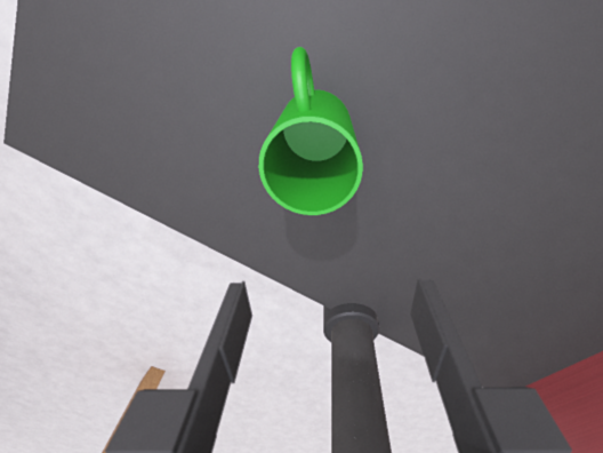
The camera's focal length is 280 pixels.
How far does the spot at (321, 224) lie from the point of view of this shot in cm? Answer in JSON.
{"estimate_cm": 36}
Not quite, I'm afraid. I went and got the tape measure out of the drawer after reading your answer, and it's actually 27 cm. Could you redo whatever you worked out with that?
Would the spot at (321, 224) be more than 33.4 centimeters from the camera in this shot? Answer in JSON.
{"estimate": false}
